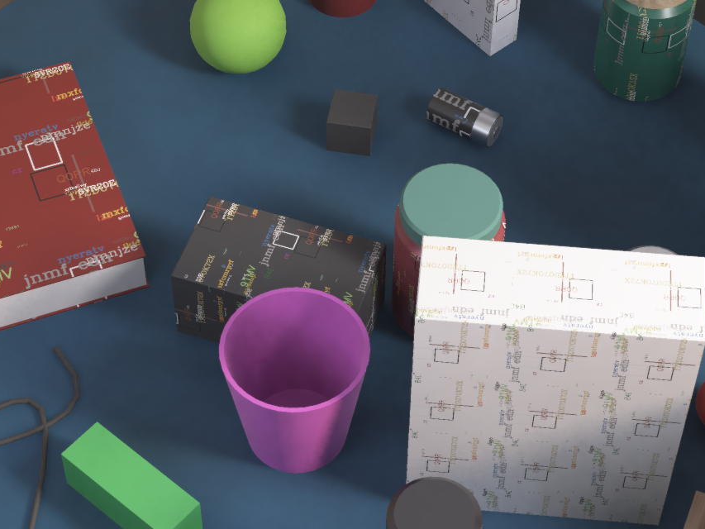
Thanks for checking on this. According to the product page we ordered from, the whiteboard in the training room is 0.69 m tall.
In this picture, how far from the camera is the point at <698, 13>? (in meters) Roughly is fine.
about 1.81 m

